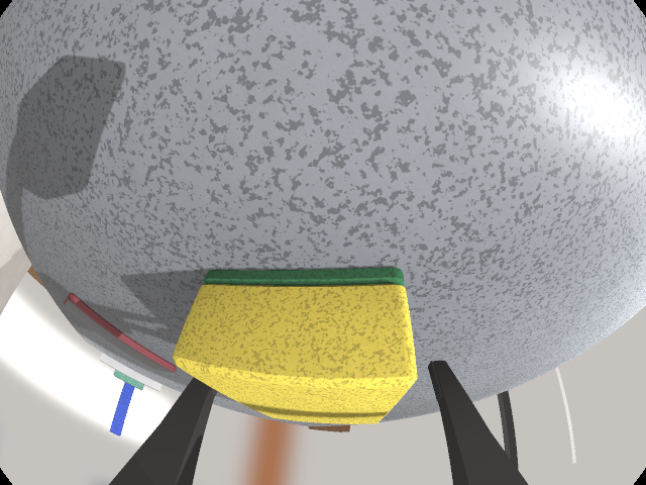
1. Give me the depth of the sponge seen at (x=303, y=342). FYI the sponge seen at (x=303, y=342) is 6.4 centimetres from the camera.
6.4 centimetres
